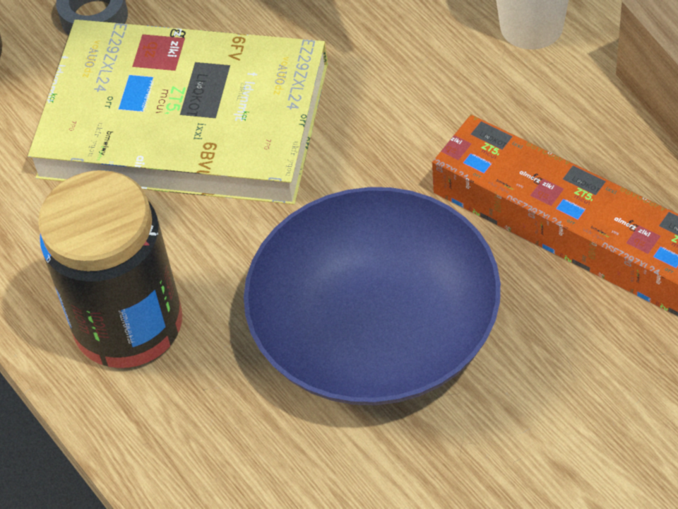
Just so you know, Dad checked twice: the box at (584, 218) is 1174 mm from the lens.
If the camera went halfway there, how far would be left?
587 mm.

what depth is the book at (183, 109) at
1266 mm.

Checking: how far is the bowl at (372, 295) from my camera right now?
1191 mm.

